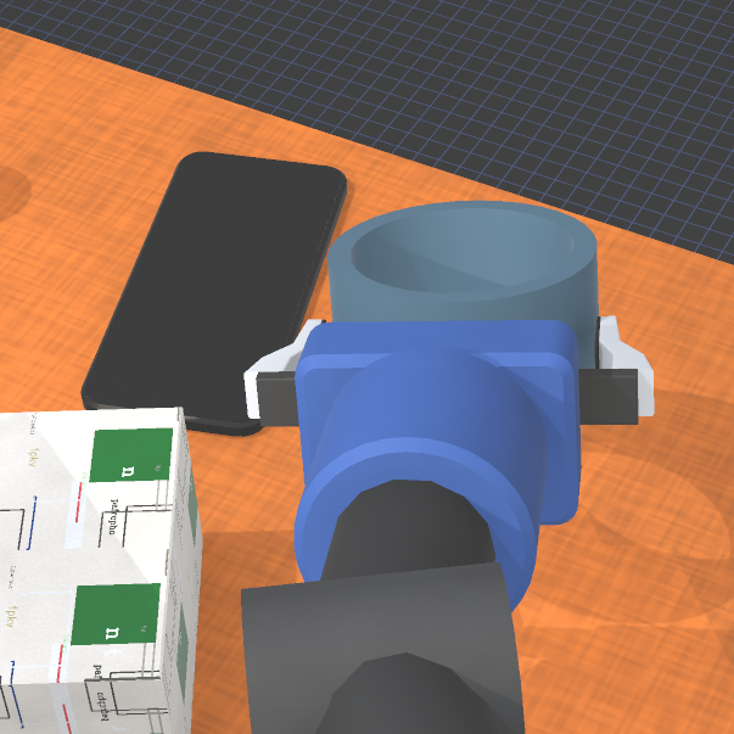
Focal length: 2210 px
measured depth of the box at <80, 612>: 72.2 centimetres
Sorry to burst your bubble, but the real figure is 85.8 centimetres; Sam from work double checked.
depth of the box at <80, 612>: 85.8 centimetres
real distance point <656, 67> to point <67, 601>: 221.9 centimetres
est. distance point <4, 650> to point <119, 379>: 23.3 centimetres
